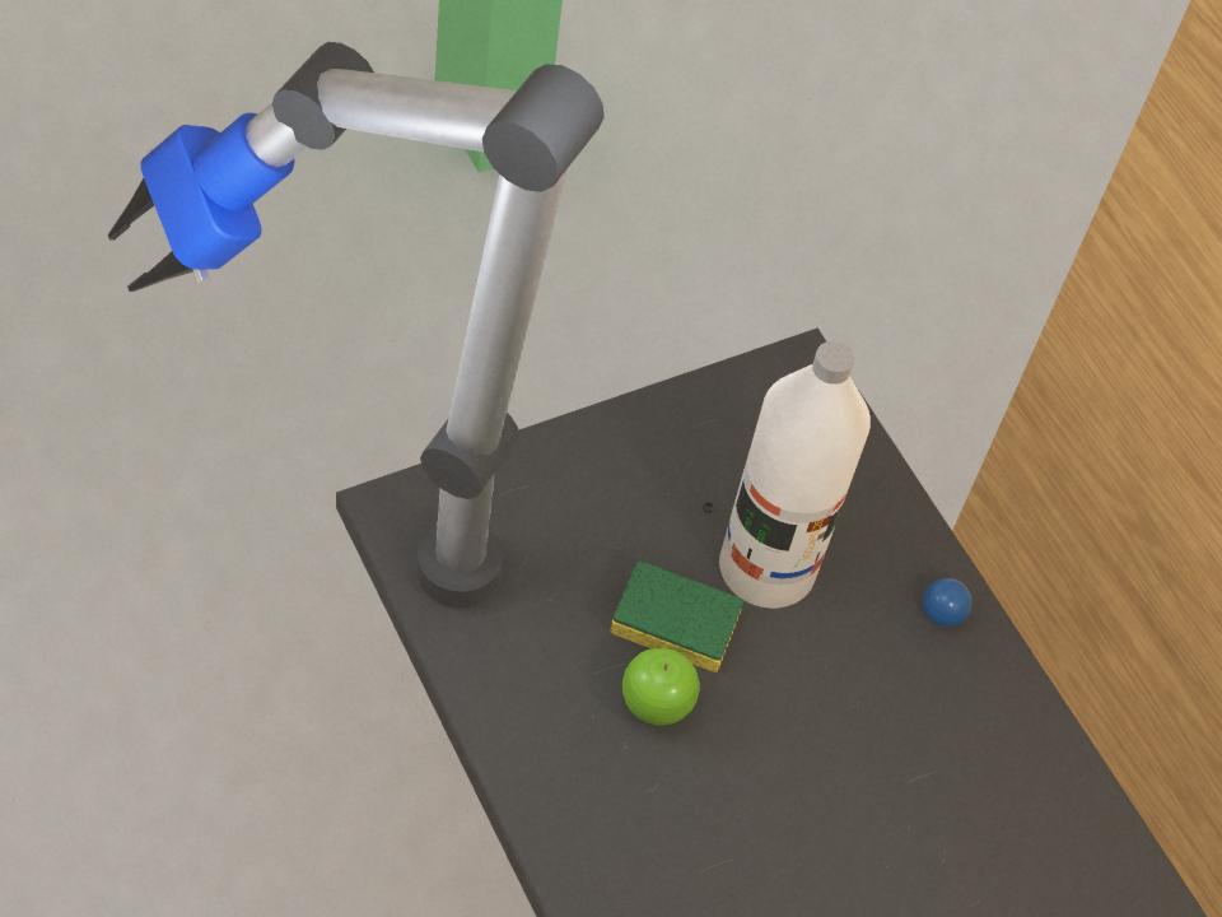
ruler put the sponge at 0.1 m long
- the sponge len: 0.1 m
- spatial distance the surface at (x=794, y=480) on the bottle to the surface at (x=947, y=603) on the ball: 0.2 m
